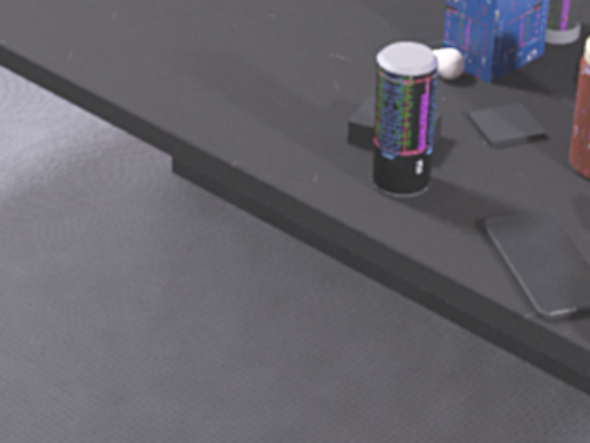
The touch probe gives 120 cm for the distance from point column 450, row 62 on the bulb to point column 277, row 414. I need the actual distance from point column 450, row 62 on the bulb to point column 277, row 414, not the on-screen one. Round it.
120 cm
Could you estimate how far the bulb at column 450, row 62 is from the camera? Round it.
186 cm
